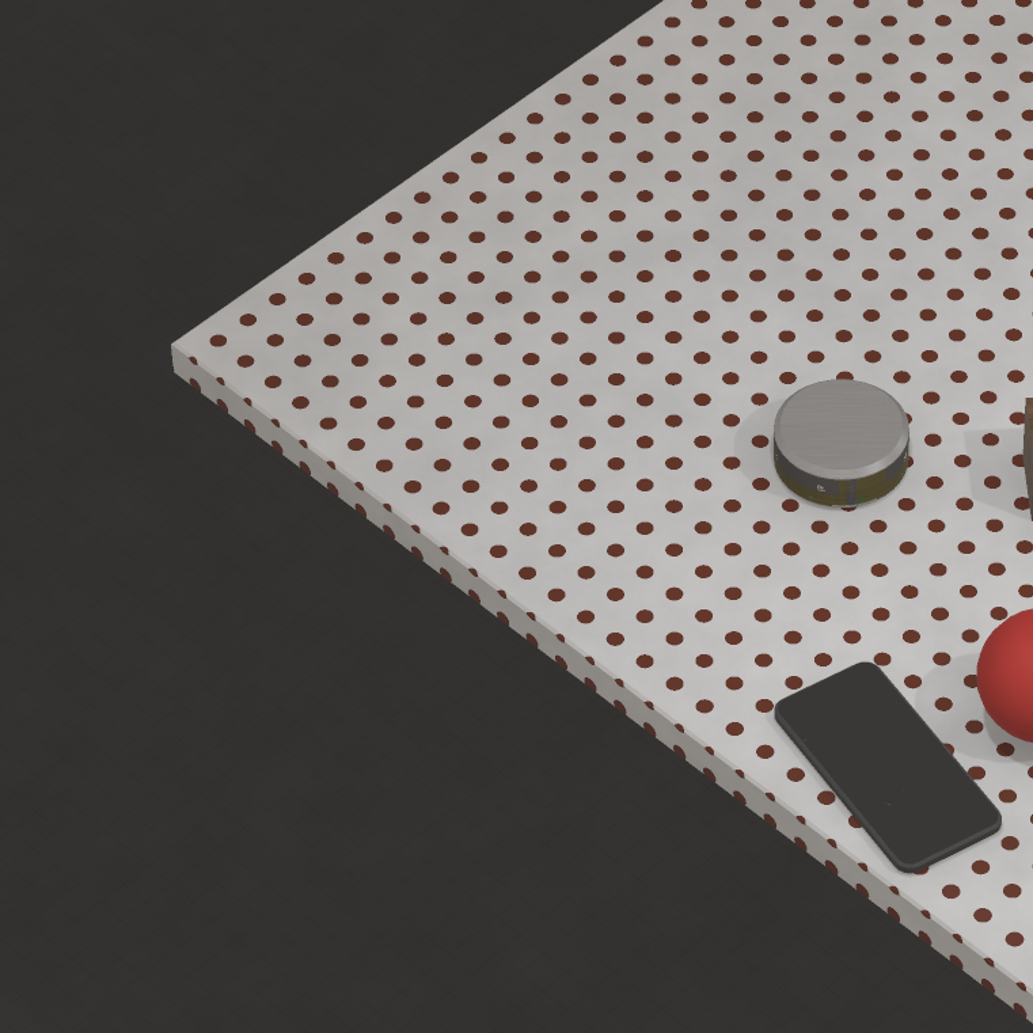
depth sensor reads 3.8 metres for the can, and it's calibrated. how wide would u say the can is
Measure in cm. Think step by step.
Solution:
Distance from the camera ≈ 380.0 cm (as stated)
Edges: (774, 443), (908, 443)
Size in the image = 908 - 774 = 134 px
Focal length ≈ 6320 px
Physical size = distance from the camera * size in the image / focal length = 380.0 * 134 / 6320 = 8.1 cm
